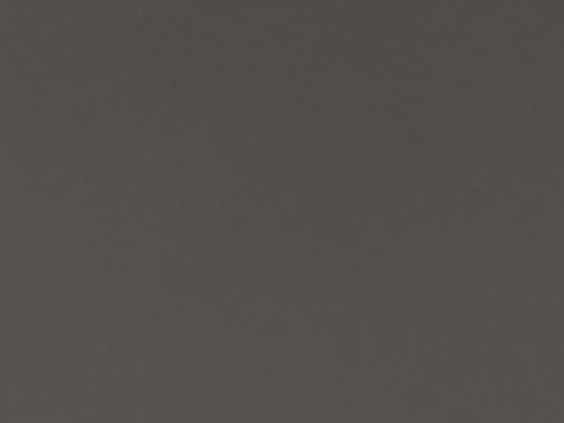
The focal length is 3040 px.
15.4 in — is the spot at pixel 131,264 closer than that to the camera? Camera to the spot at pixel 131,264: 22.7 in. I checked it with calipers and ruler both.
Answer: no
